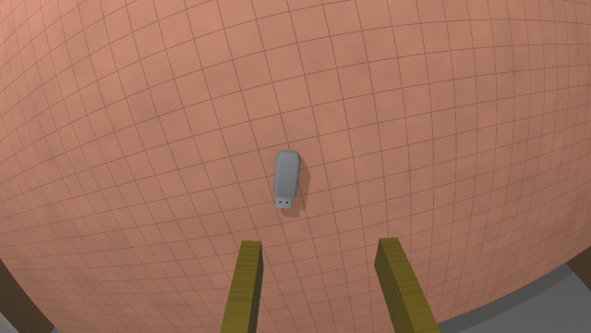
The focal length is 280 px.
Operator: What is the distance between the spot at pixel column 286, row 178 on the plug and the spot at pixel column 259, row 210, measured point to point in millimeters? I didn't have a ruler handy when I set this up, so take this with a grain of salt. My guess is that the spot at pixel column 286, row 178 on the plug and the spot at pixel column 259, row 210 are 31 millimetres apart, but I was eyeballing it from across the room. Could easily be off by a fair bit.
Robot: 42
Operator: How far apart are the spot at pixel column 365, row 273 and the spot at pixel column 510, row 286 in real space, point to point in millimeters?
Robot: 250
